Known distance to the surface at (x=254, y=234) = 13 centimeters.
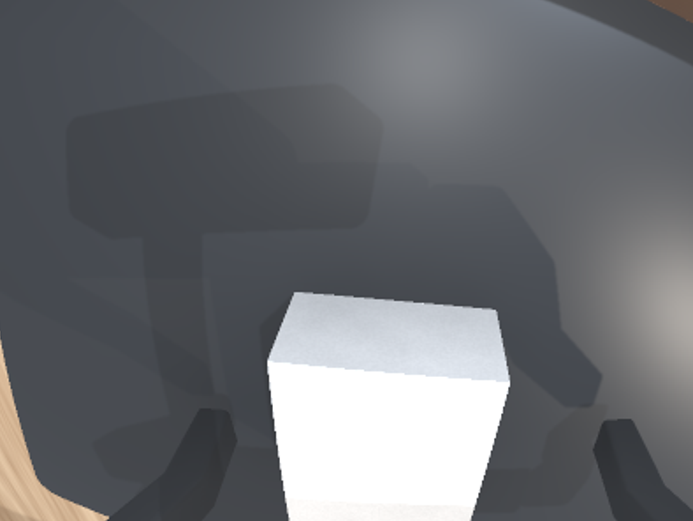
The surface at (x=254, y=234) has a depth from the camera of 13 centimeters.
